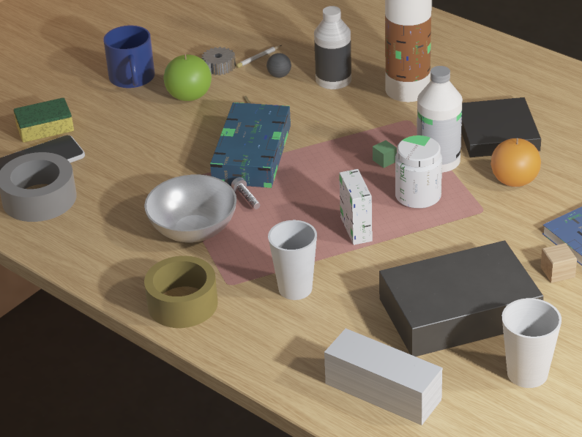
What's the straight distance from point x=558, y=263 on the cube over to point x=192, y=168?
0.62 m
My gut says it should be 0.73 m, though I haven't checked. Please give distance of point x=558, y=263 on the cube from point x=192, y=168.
0.62 m
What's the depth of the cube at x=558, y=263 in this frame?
2.08 m
